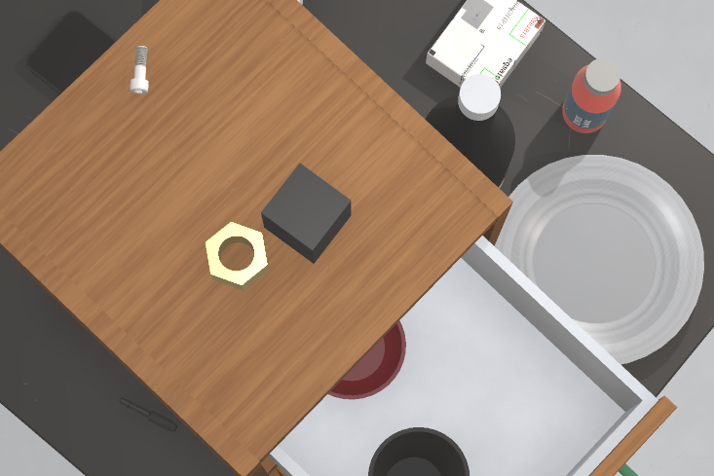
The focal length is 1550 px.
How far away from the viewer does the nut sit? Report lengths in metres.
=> 1.05 meters
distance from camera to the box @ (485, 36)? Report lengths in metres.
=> 1.42 meters
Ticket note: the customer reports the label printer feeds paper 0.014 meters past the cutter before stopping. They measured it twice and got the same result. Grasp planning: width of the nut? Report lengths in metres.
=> 0.038 meters
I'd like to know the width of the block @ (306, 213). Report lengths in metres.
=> 0.048 meters
